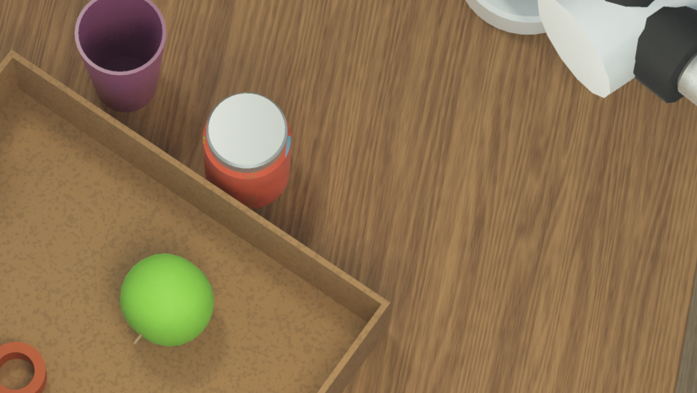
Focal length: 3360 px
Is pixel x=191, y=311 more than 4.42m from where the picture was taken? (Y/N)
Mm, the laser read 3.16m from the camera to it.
N
